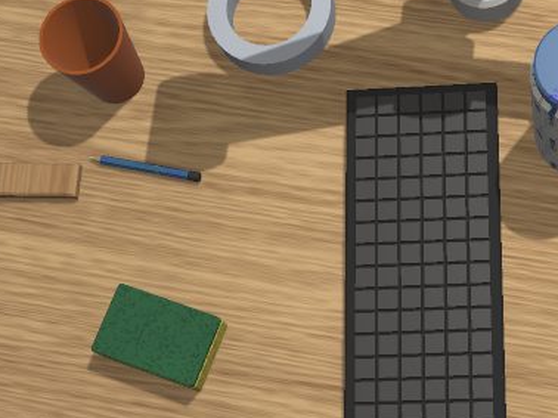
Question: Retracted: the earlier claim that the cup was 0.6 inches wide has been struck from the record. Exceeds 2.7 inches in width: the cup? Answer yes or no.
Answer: Yes

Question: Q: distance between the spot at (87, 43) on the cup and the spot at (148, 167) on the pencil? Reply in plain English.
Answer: Straight line: 4.9 inches.

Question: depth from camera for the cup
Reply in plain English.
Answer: The depth is 44.1 inches.

